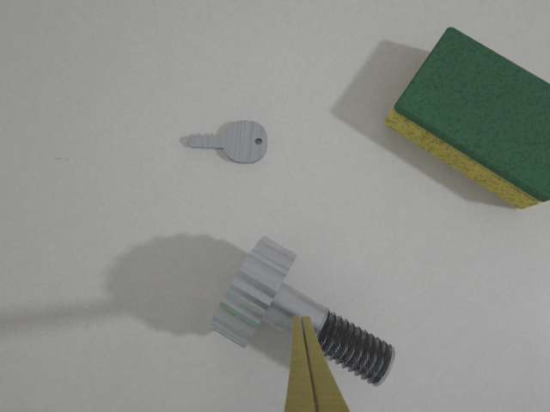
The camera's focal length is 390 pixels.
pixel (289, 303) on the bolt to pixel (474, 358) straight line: 10cm
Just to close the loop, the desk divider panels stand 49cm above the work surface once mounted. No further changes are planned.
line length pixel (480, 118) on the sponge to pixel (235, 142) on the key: 13cm
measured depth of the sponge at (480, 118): 20cm
